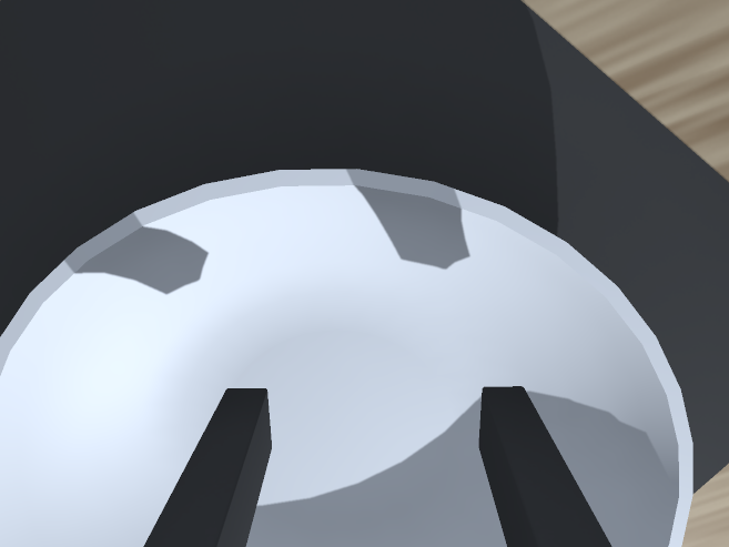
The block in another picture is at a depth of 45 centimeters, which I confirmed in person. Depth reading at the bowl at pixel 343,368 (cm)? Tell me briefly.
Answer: The bowl at pixel 343,368 sits 15.4 cm from the camera.
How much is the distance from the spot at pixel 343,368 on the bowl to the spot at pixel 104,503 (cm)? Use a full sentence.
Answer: A straight line from the spot at pixel 343,368 on the bowl to the spot at pixel 104,503 would be 7.3 cm long.
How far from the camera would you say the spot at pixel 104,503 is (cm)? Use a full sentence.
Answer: Along the camera's viewing axis, the spot at pixel 104,503 is 15.3 cm out.
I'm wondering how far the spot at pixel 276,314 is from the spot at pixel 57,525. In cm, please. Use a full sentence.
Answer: As the crow flies, the spot at pixel 57,525 to the spot at pixel 276,314 is 7.6 cm.
